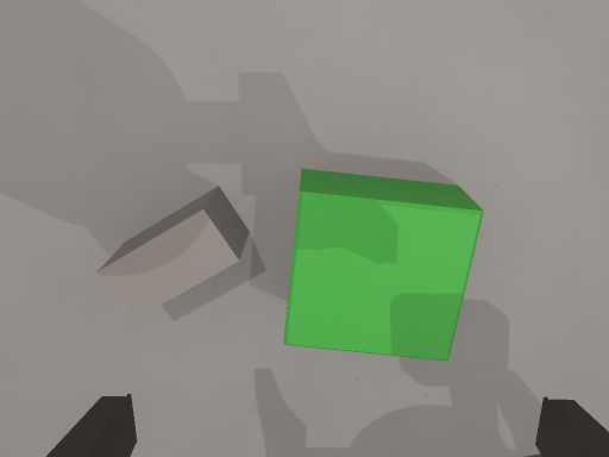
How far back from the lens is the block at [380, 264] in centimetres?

15.9

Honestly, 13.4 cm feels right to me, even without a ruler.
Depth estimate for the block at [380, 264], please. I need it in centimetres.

15.9

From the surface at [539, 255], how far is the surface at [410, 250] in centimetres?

6.3

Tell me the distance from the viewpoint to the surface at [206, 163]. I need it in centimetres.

18.1

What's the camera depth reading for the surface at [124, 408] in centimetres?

10.2

